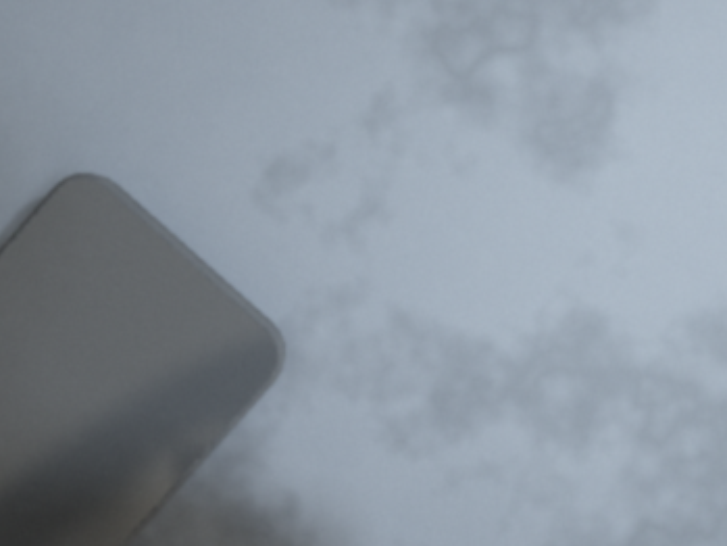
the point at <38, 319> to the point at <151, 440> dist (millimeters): 43
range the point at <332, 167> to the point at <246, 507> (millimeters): 96
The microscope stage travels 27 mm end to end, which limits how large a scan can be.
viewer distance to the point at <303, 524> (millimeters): 172
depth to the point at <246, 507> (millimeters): 170
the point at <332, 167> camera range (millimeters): 169
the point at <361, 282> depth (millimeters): 171
